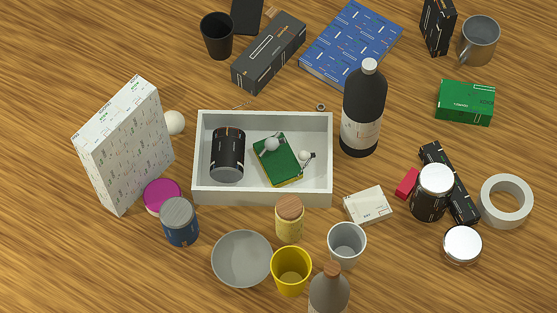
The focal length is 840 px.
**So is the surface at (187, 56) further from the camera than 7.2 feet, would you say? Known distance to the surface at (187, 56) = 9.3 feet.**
Yes.

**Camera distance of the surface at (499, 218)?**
8.1 feet.

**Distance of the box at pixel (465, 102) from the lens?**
8.7 feet.

